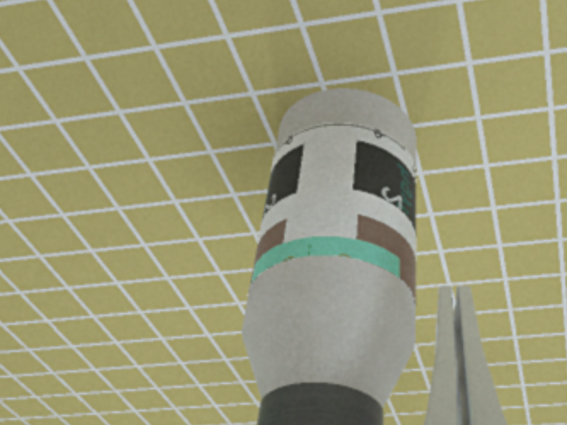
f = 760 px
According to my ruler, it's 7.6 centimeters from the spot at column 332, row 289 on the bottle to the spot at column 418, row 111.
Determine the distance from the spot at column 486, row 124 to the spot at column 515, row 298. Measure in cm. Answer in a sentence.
It comes to 10 cm.
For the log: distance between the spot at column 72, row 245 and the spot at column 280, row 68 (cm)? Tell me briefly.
Straight line: 12.8 cm.
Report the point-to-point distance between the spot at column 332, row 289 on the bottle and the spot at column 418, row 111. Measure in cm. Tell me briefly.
7.6 cm
